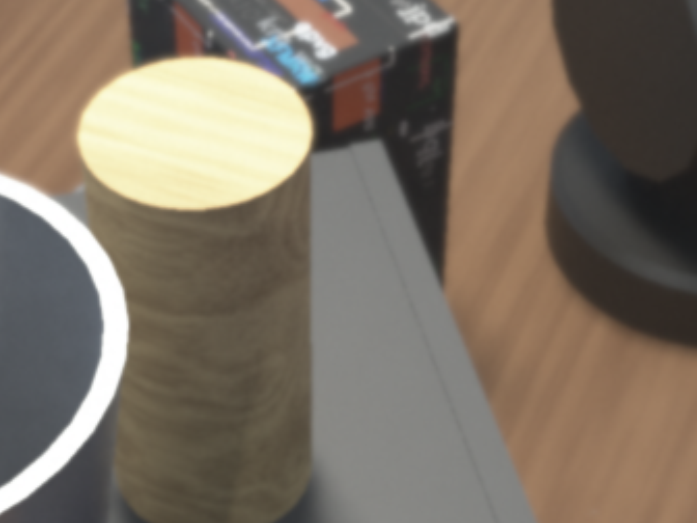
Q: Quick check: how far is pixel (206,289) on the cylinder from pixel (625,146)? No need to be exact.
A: 16 in
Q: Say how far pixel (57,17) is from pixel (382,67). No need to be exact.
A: 12 in
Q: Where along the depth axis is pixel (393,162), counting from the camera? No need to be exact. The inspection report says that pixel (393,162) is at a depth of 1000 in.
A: Roughly 25 in. The 1000 in figure must have the wrong number or unit.
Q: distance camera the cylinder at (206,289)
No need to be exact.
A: 14 in
